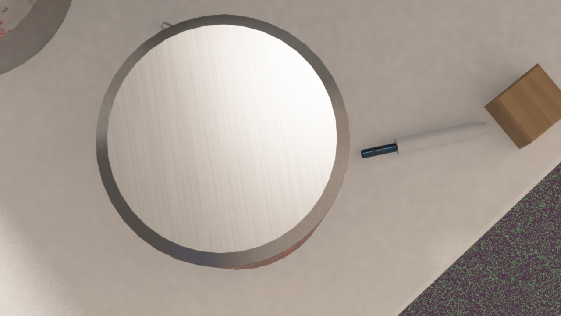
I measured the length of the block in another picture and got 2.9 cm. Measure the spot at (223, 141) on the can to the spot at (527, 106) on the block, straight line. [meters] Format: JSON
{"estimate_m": 0.142}
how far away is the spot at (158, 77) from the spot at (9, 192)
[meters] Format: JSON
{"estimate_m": 0.133}
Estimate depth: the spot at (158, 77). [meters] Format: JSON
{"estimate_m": 0.304}
